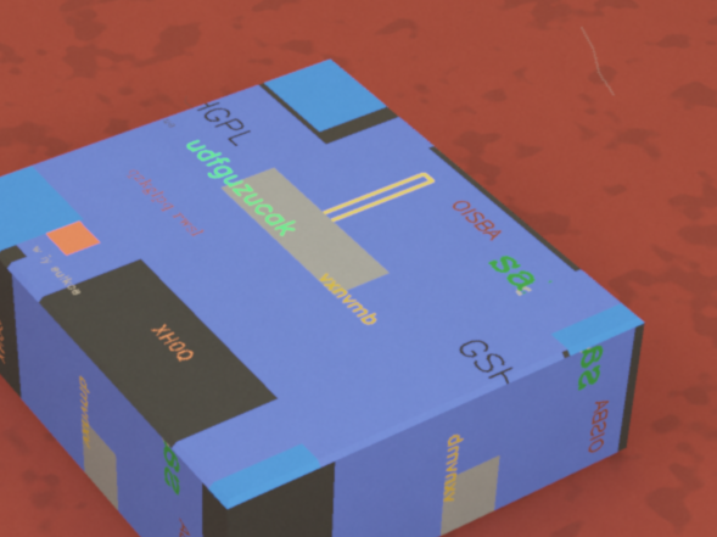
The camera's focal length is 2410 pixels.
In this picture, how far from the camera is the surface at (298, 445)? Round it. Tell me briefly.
Around 34 centimeters.
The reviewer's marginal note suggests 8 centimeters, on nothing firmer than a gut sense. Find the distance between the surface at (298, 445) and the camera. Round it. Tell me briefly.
The surface at (298, 445) sits about 34 centimeters away.
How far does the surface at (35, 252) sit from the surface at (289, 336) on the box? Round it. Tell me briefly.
It comes to 4 centimeters.
